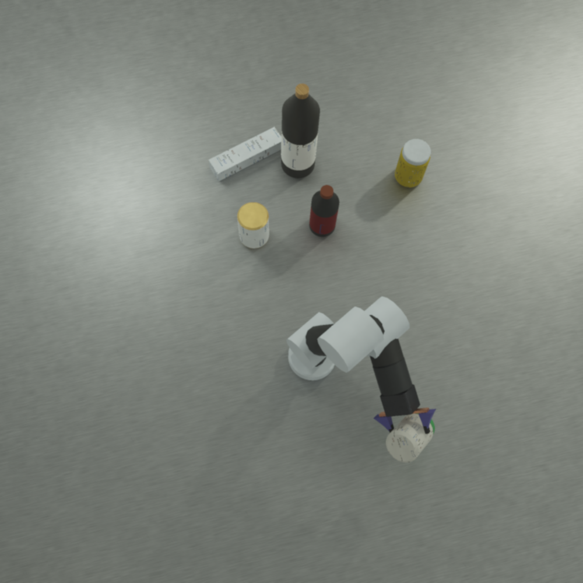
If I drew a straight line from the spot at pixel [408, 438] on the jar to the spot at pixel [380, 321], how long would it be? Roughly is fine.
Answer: I'd say 23 cm.
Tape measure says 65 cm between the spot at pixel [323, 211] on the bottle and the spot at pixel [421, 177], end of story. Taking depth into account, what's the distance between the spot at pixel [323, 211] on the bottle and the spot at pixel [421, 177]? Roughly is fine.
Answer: According to the information above, 65 cm.
